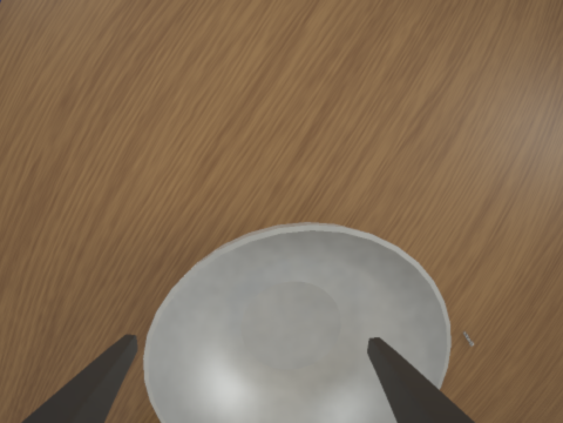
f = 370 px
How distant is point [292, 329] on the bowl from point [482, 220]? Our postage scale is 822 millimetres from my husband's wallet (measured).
187 millimetres

